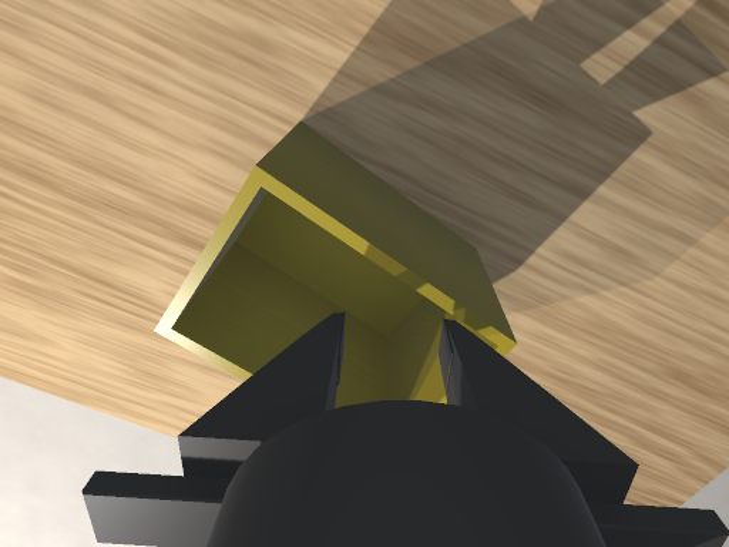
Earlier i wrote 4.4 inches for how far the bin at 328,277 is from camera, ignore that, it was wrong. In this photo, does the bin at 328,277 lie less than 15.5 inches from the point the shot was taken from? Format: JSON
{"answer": true}
